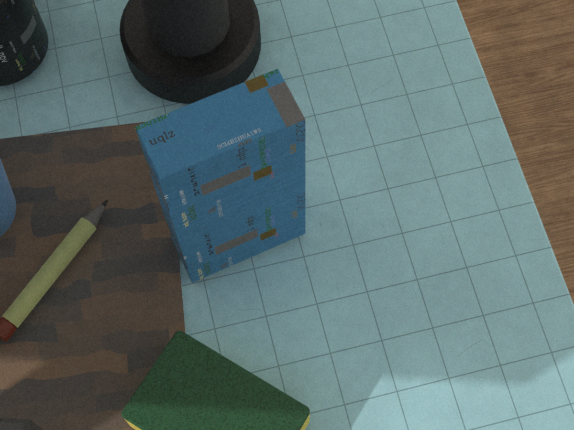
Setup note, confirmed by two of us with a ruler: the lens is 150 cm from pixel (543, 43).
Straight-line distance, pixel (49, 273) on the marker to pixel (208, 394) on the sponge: 12.1 cm.
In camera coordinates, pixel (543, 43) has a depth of 150 cm.
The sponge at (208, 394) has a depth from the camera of 50.9 cm.
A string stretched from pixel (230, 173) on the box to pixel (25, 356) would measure 17.8 cm.
